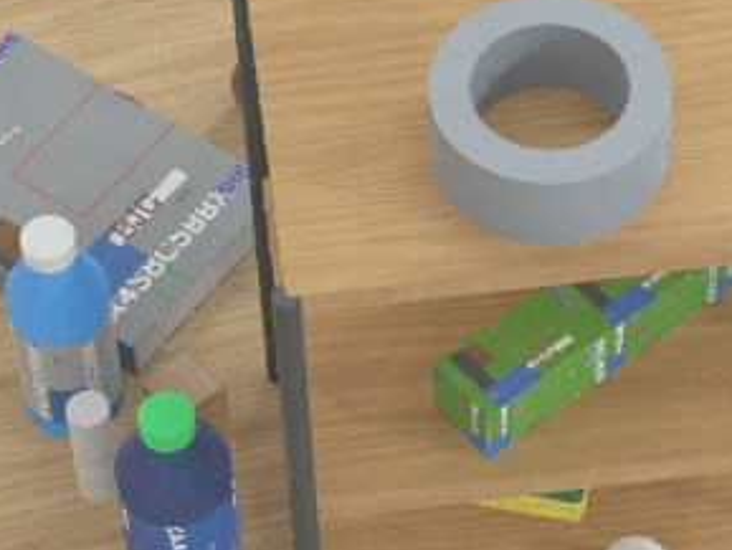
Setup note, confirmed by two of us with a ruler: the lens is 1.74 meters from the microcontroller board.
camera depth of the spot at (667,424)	1.89 meters.
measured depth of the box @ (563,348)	1.87 meters.
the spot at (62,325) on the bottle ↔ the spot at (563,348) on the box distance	0.32 meters.
